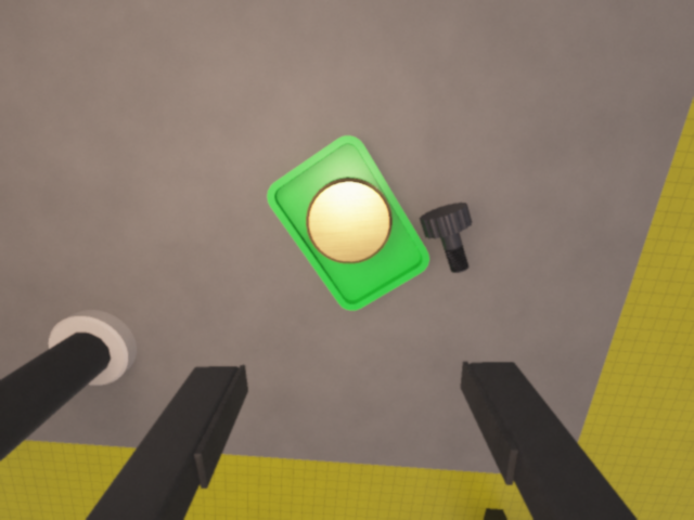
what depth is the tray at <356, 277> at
38.5 cm
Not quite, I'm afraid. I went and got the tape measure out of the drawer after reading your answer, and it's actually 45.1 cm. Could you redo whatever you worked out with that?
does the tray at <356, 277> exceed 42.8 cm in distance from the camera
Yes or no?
Yes
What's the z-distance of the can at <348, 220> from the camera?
38.9 cm
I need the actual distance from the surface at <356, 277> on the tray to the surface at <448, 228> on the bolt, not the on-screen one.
13.6 cm
